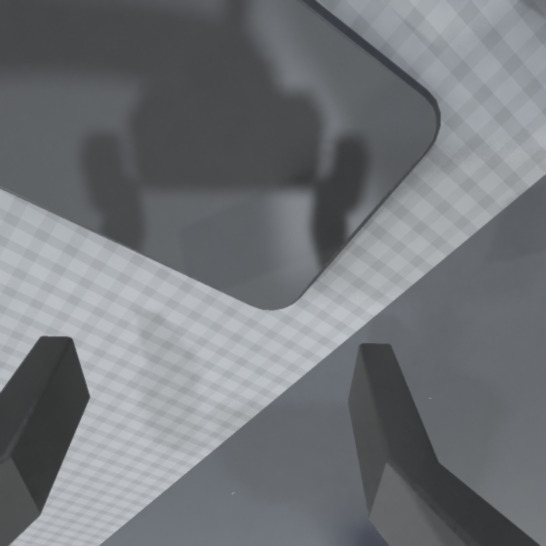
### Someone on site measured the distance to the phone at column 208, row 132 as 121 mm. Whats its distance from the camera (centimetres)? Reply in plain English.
12.1 cm.

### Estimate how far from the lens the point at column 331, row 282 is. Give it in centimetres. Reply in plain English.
That's 16.6 cm.

